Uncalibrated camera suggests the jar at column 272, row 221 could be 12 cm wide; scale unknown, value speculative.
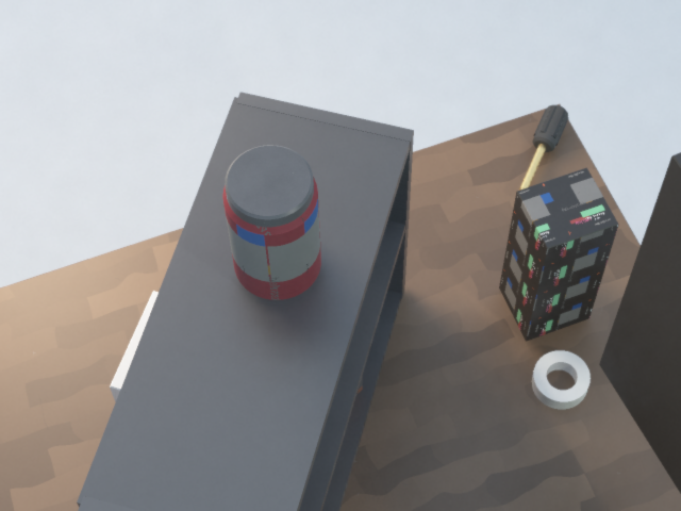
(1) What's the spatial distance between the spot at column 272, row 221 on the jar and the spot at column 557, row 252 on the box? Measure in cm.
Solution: The vector from the spot at column 272, row 221 on the jar to the spot at column 557, row 252 on the box has a length of 36.8 cm.
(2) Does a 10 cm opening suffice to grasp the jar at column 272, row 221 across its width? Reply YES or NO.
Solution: YES.
